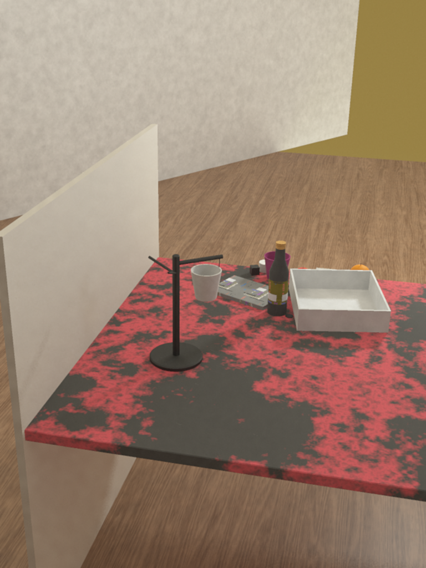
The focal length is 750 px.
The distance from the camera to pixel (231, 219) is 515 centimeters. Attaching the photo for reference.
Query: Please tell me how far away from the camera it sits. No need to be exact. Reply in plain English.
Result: Based on your figure, 515 centimeters.
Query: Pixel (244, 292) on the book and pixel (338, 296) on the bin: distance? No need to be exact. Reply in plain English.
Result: I get 30 centimeters.
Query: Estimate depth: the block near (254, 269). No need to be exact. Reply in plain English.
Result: That's 258 centimeters.
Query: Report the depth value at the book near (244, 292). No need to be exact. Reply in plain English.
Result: Depth: 244 centimeters.
